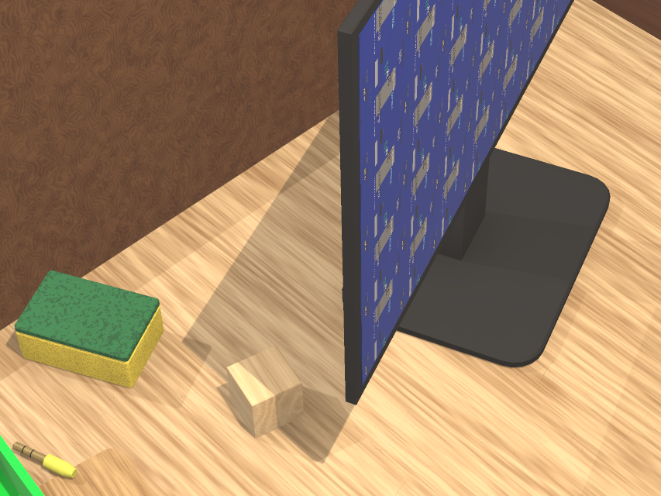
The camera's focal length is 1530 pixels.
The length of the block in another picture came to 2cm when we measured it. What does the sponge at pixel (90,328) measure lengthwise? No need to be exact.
I'd say 10cm.
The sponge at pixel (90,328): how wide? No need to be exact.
Somewhere near 7cm.
